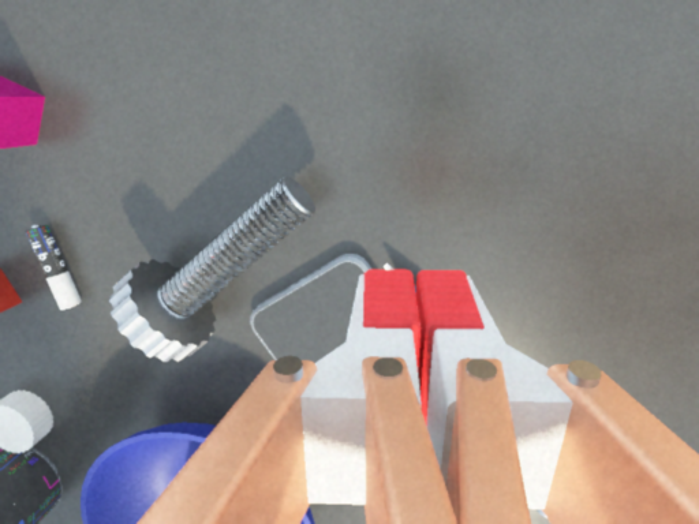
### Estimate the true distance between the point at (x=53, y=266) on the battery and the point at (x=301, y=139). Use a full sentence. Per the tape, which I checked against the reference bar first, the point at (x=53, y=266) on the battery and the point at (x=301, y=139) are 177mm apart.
The vector from the point at (x=53, y=266) on the battery to the point at (x=301, y=139) has a length of 177mm.

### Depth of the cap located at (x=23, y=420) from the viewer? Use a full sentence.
The camera sees the cap located at (x=23, y=420) at a depth of 340mm.

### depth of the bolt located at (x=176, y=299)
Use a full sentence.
The bolt located at (x=176, y=299) has a depth from the camera of 264mm.

